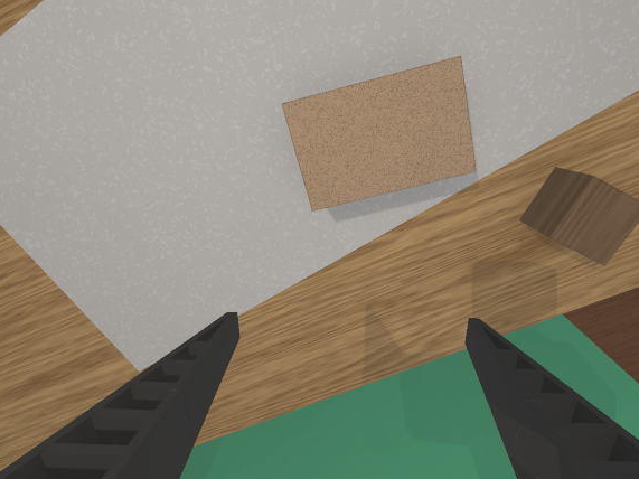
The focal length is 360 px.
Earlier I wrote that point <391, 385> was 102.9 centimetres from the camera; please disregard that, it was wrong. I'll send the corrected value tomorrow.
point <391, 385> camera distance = 75.8 centimetres.
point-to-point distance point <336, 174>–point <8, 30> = 26.6 centimetres.
